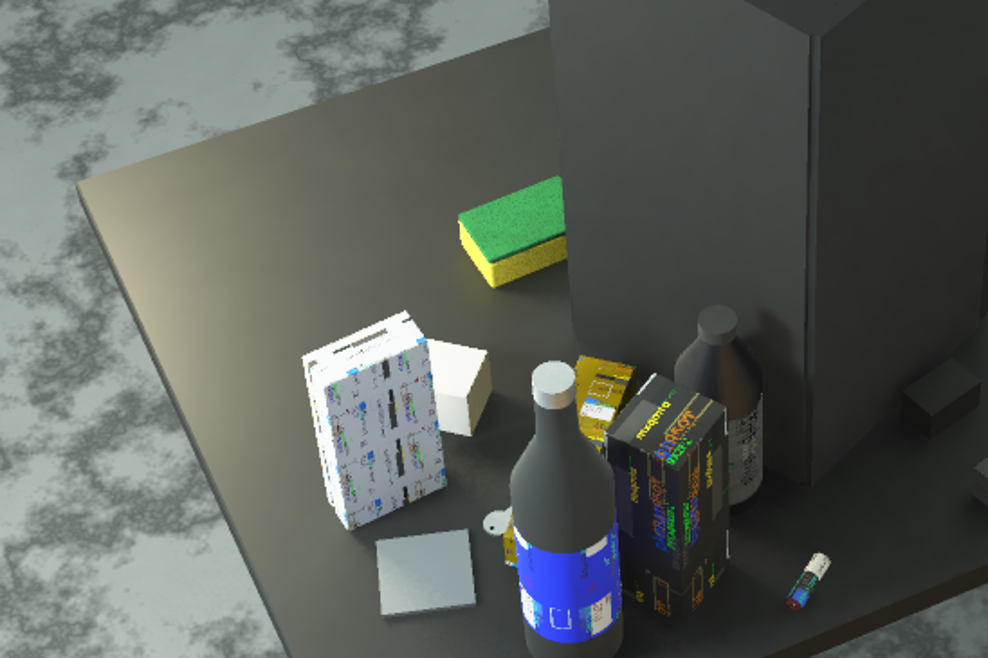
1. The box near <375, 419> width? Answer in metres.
I'd put it at 0.1 meters.
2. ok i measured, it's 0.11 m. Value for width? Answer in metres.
0.11 meters wide.
